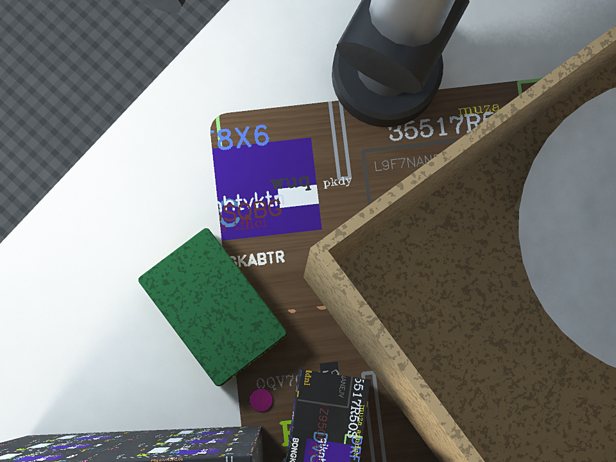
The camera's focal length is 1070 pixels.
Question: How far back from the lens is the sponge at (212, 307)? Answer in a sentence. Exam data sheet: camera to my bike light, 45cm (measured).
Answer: The distance between the lens and the sponge at (212, 307) is 86.7cm.

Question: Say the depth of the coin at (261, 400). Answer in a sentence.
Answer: The distance from the camera to the coin at (261, 400) is 88.6cm.

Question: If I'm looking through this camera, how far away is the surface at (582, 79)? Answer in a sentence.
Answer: The surface at (582, 79) has a depth from the camera of 85.9cm.

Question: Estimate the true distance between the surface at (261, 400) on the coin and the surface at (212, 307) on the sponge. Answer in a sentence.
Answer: A string stretched from the surface at (261, 400) on the coin to the surface at (212, 307) on the sponge would measure 9cm.

